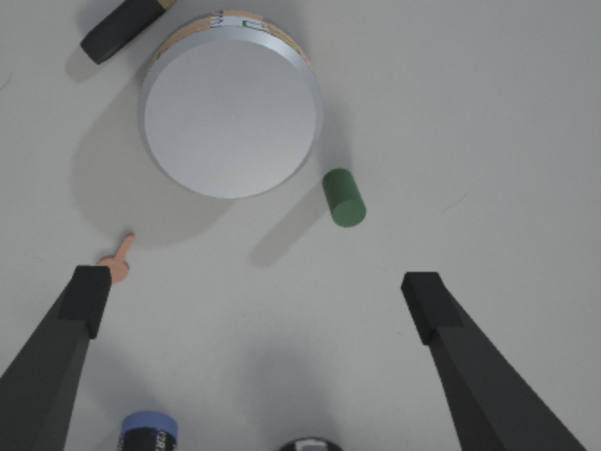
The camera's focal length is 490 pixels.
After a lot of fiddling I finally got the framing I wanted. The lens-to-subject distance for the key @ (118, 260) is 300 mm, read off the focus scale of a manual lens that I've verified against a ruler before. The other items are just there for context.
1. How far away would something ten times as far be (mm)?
It works out to 3000 mm.
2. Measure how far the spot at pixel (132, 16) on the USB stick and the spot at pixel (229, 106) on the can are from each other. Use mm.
It comes to 60 mm.
